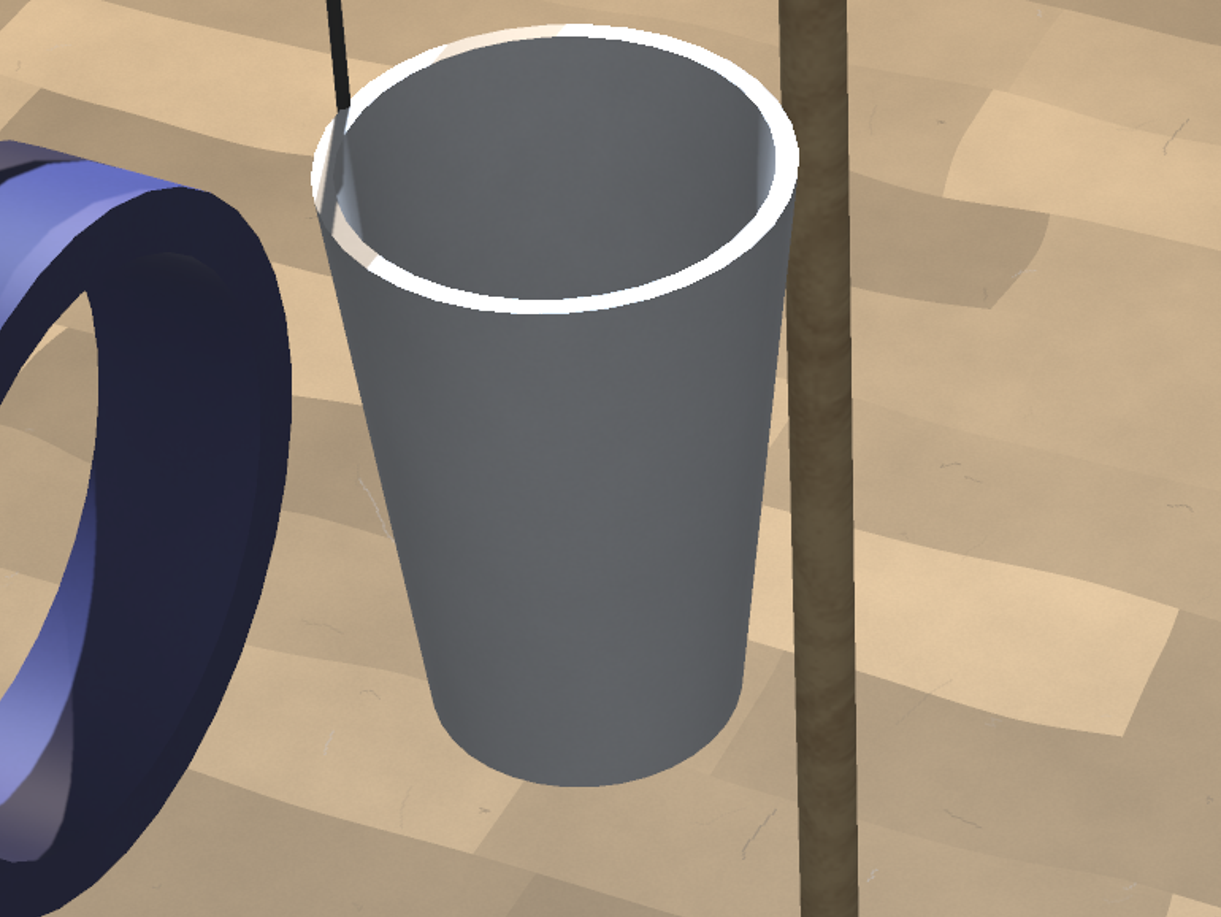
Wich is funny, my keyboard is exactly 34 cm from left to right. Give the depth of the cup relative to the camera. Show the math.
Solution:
Real size ~ 10.9 cm
Endpoints: (490, 767), (570, 26)
Size in the image = sqrt((570 - 490)**2 + (767 - 26)**2) = 745 px
Focal length ~ 4710 px
Depth = focal length * real size / size in the image = 4710 * 10.9 / 745 = 68.9 cm
